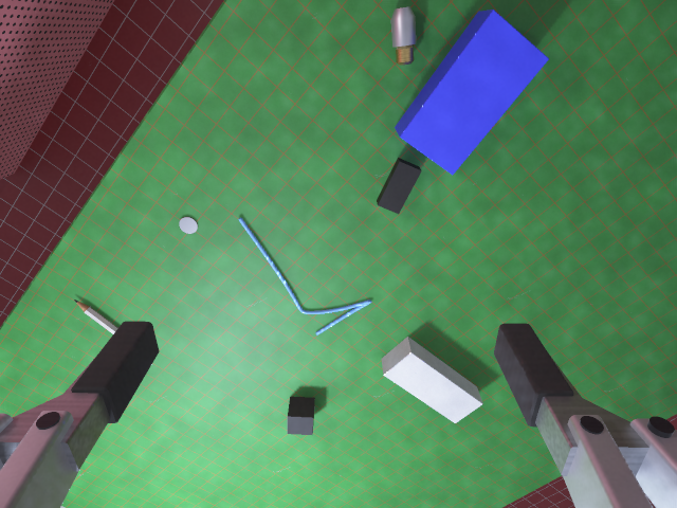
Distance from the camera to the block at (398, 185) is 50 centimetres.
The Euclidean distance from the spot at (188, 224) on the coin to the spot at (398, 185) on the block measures 27 centimetres.
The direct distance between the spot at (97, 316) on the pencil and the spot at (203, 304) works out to 15.3 centimetres.
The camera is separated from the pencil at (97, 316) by 60.3 centimetres.
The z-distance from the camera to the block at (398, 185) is 50 centimetres.
